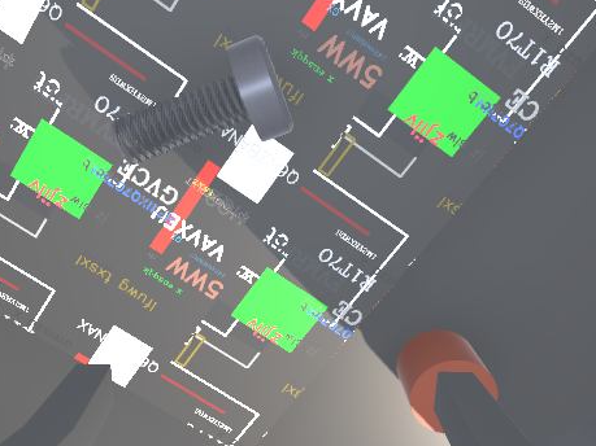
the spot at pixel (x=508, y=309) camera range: 21 cm
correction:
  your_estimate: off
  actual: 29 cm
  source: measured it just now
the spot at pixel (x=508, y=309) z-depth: 29 cm
